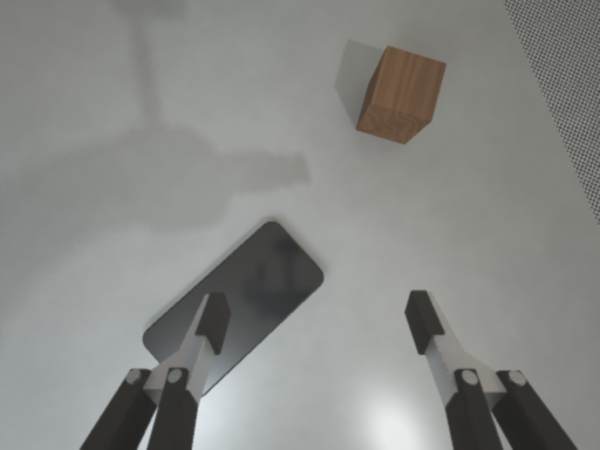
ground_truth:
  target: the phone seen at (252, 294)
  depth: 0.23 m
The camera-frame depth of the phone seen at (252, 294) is 0.23 m.
